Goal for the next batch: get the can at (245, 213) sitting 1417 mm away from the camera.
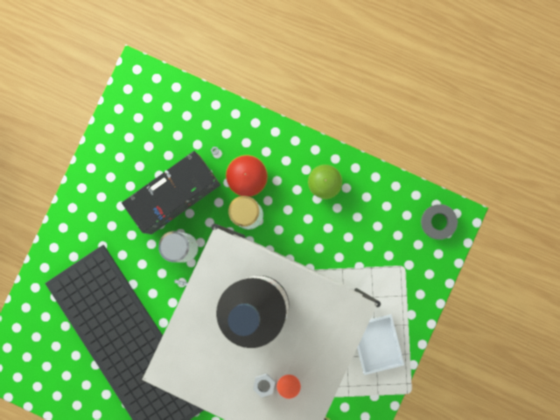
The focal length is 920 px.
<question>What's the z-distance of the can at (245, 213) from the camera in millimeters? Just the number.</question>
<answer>1586</answer>
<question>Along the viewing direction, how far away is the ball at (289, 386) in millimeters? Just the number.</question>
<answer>1155</answer>
